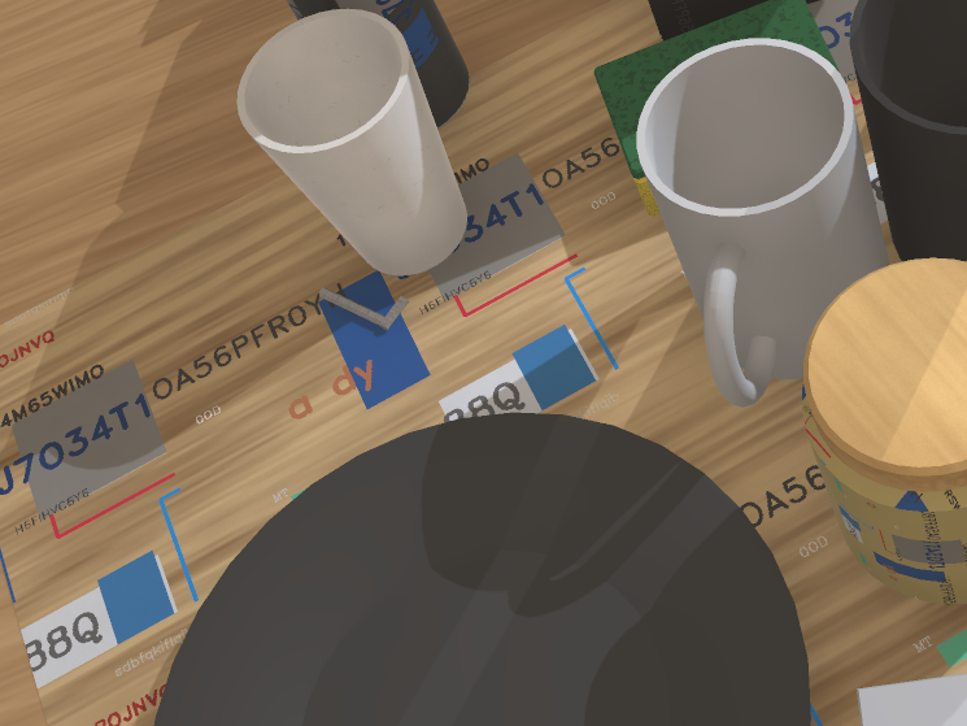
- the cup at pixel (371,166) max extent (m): 0.111
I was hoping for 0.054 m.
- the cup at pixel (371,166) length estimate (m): 0.111
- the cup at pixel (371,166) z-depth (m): 0.687
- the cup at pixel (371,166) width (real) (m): 0.06
